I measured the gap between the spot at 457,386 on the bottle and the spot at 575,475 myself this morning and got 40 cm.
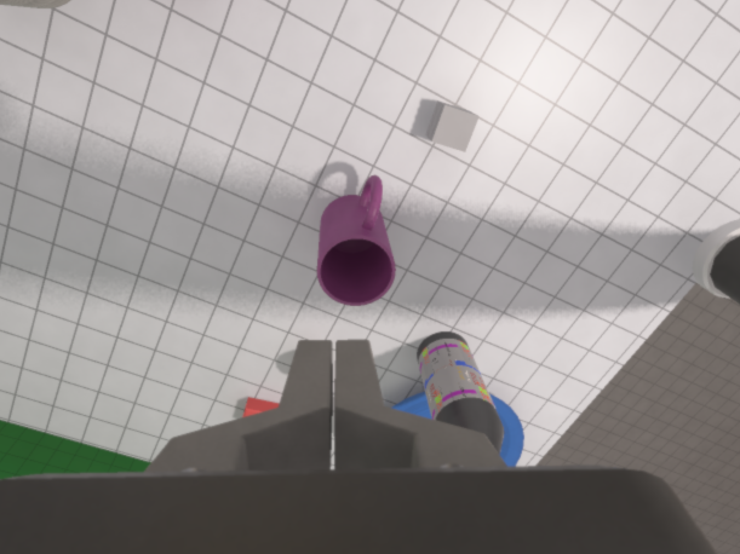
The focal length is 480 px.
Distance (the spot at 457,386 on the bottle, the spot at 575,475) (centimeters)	40
